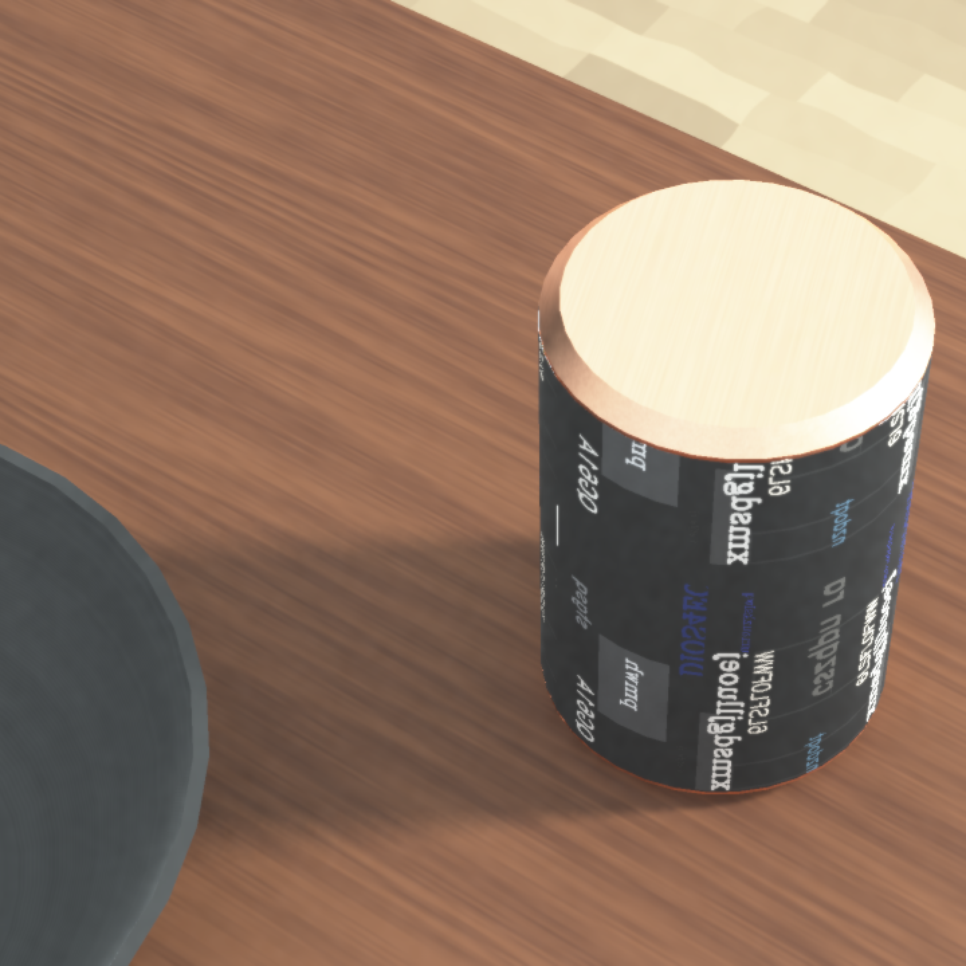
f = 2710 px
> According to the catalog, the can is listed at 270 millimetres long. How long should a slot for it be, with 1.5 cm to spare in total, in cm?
28.5 cm
